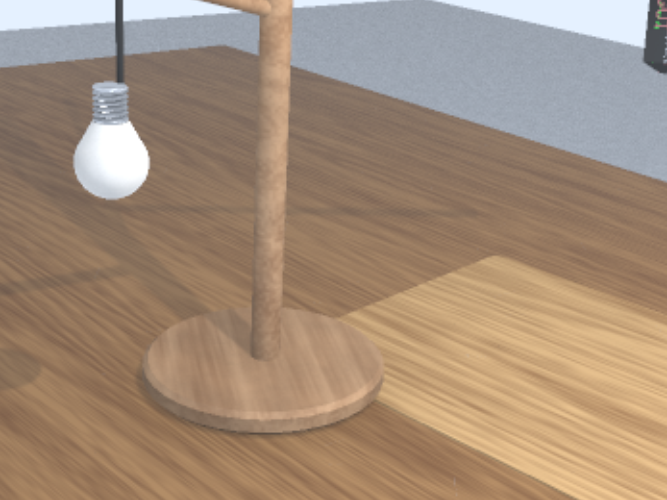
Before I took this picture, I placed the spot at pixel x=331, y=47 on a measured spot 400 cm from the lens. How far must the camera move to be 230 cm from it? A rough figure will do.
Going by the figure you gave, it's 170 cm.
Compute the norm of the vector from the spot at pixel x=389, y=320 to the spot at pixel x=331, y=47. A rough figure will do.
A straight line from the spot at pixel x=389, y=320 to the spot at pixel x=331, y=47 would be 350 cm long.
